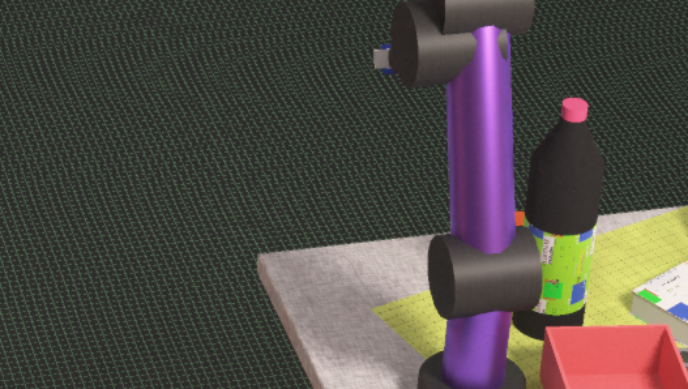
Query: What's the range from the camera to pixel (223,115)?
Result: approx. 5.21 m
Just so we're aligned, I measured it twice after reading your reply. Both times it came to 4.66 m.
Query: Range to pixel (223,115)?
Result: 4.66 m
